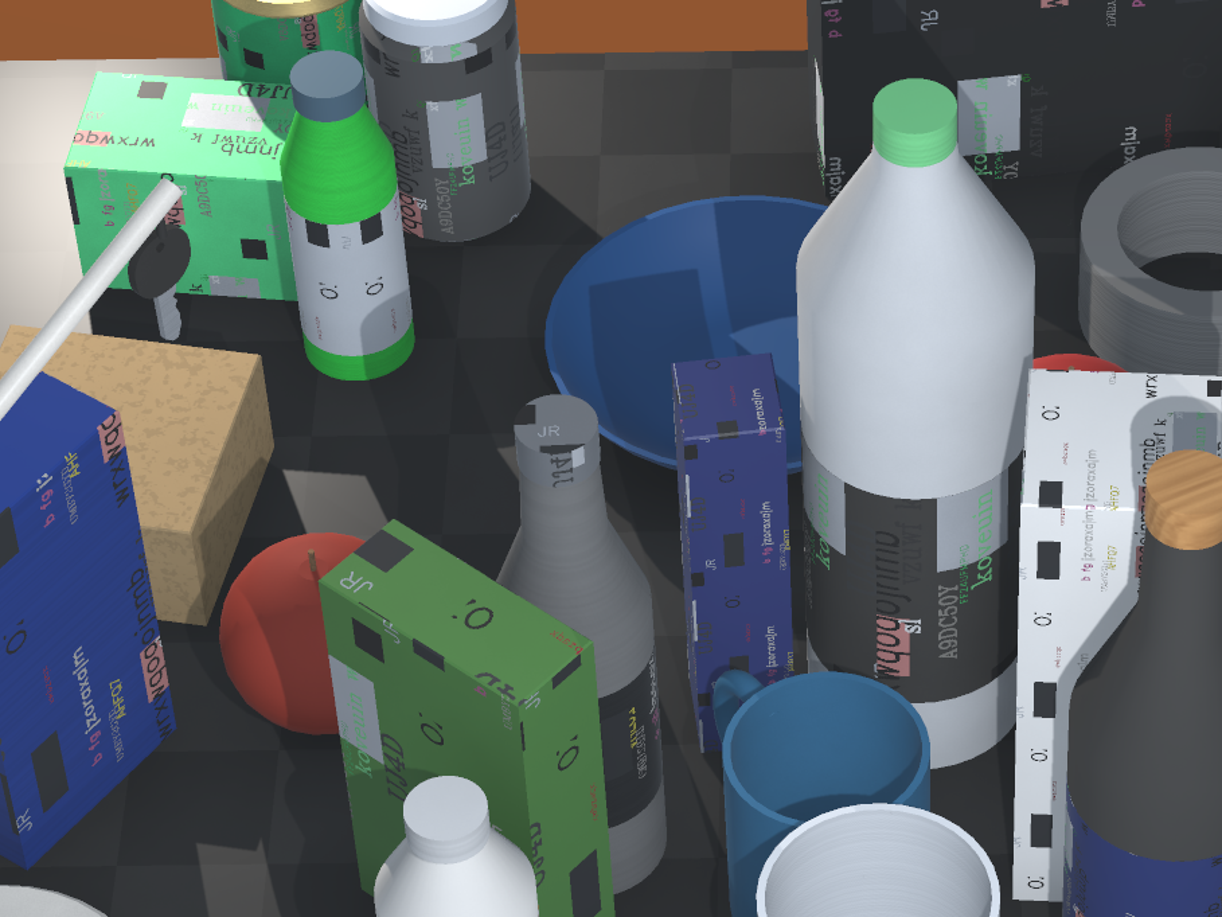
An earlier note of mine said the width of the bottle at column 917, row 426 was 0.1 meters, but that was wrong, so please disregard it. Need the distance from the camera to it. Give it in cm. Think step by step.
Real span ≈ 8.4 cm
Endpoints: (800, 423), (1025, 423)
Span in the image = 1025 − 800 = 225 px
Focal length ≈ 4630 px
Distance = focal length × real span ÷ span in the image = 4630 × 8.4 ÷ 225 = 172.9 cm
